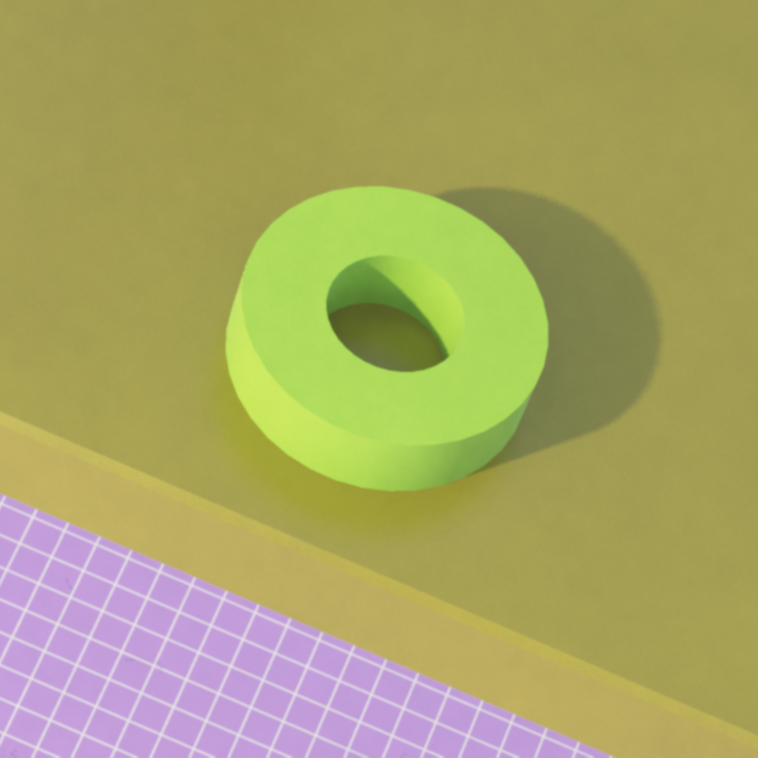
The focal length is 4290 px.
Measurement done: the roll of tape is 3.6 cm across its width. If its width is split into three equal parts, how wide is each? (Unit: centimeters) 1.2 cm
